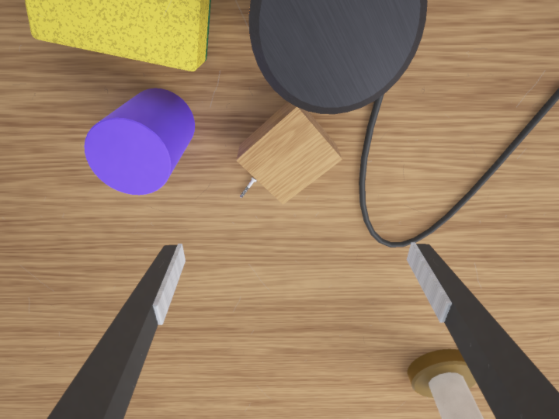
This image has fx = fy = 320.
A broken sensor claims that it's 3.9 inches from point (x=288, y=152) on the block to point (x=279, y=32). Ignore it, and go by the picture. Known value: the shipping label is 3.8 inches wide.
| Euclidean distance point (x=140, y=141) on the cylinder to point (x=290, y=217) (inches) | 6.3 |
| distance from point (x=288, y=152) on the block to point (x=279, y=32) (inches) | 5 |
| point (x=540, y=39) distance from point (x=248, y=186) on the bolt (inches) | 9.6 |
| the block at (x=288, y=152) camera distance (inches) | 9.5 |
